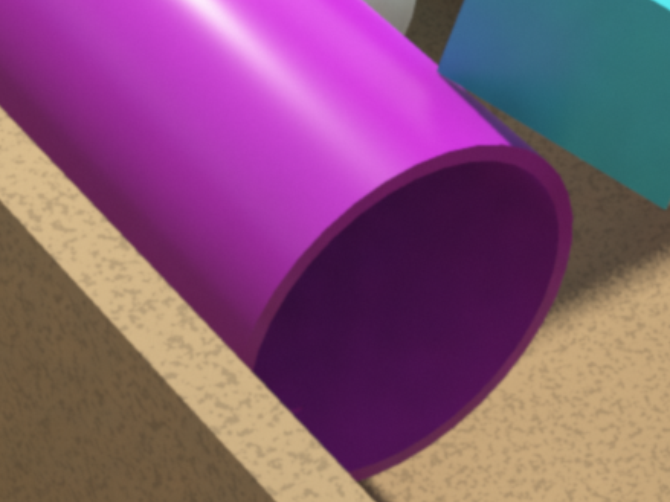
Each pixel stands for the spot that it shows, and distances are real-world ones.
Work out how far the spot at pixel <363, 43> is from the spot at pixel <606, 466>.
That's roughly 109 millimeters.
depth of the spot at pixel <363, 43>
Depth: 402 millimeters.
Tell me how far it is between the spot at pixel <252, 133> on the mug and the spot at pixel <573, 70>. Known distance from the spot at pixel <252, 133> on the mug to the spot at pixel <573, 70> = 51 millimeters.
It's 51 millimeters, as stated.
